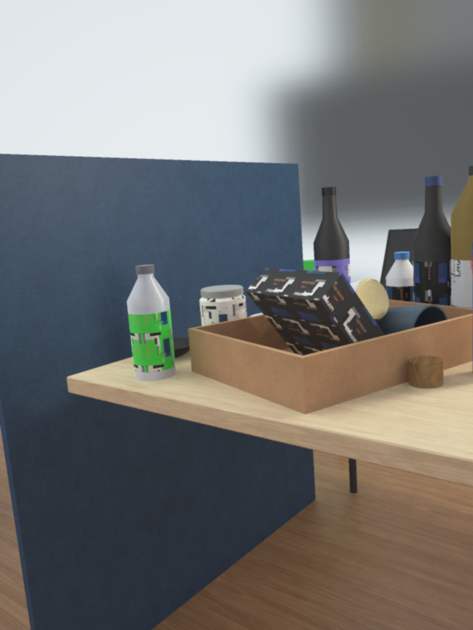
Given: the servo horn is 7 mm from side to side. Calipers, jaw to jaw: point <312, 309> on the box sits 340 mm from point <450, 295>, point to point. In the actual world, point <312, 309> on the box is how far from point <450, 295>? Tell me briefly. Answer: I get 340 mm.
